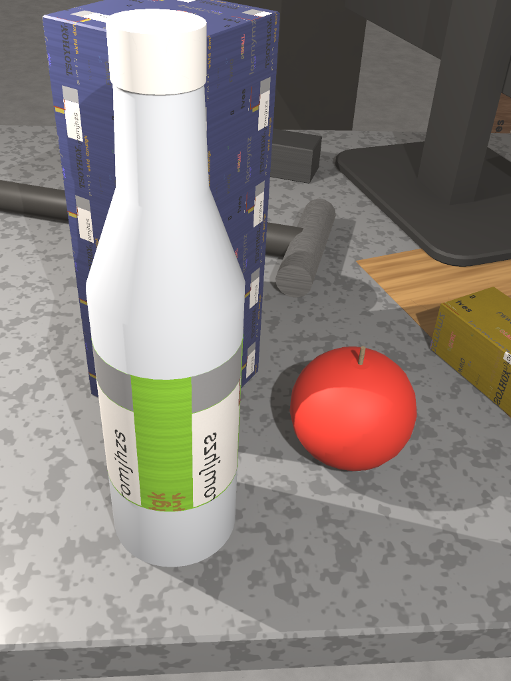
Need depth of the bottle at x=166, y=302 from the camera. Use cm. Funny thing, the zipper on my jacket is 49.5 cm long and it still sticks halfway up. 24.2 cm
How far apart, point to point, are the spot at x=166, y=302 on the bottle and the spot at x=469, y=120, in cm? 42.3 cm
